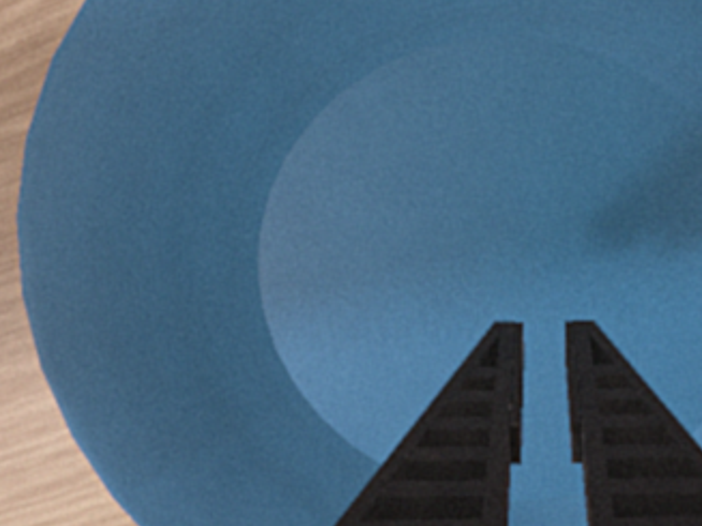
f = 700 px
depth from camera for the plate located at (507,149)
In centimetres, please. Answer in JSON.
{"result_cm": 16.3}
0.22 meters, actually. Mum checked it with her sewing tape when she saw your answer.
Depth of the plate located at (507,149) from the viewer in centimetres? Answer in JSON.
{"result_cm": 22}
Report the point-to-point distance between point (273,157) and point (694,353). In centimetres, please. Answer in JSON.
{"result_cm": 15.9}
